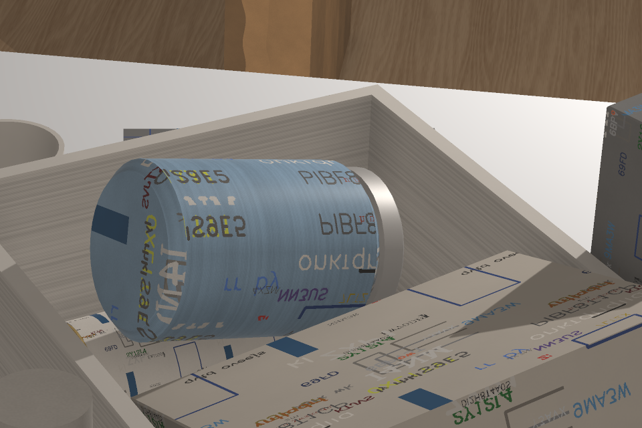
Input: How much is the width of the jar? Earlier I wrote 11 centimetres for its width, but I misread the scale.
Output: Approximately 8.5 centimetres.
